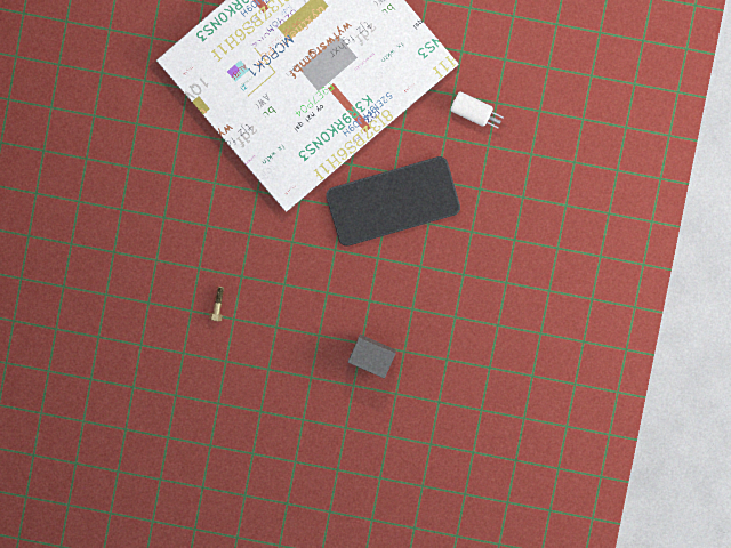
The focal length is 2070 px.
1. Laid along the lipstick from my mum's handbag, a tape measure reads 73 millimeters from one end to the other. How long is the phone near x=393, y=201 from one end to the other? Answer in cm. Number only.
14
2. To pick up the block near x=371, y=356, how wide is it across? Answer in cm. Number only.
4
